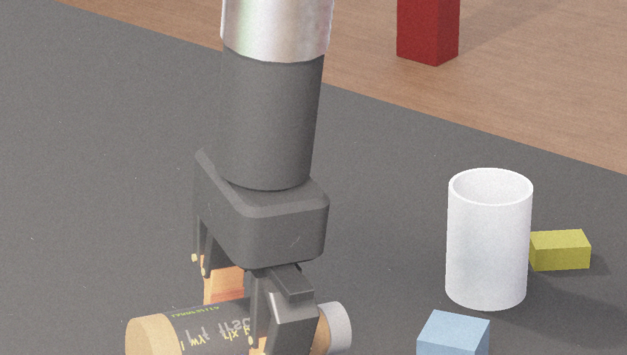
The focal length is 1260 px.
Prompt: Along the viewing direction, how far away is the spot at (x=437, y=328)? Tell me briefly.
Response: 898mm, roughly.

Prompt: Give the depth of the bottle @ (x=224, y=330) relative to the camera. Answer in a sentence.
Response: The bottle @ (x=224, y=330) sits about 677mm away.

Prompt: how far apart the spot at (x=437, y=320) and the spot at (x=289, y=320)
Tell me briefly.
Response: 295mm

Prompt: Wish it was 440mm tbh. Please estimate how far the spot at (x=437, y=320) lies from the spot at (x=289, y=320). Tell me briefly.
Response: 295mm

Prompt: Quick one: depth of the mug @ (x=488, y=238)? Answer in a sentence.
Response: The camera is 965mm from the mug @ (x=488, y=238).

